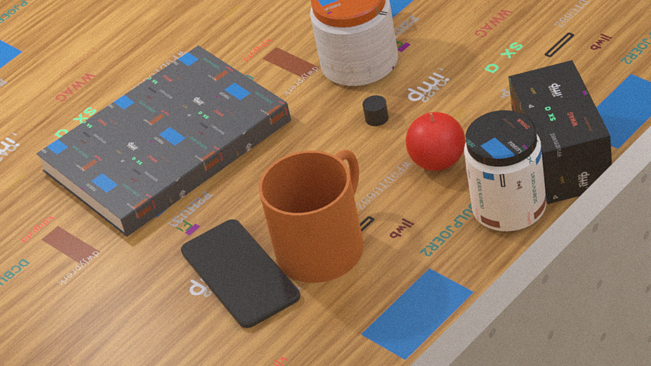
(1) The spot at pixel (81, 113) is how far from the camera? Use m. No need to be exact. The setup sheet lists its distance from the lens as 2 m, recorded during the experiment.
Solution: 2 m
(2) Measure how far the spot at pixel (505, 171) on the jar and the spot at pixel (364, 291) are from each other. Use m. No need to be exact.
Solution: 0.2 m
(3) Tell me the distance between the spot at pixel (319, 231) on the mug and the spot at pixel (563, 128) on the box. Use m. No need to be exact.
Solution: 0.3 m
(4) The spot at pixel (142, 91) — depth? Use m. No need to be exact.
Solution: 2 m
